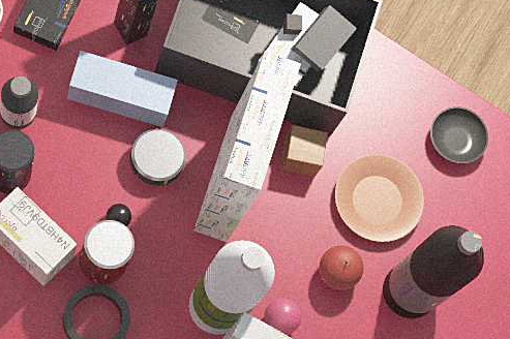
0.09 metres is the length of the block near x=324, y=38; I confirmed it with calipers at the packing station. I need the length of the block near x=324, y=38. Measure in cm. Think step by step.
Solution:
Real size = 9.0 cm, as given
Answer: 9.0 cm
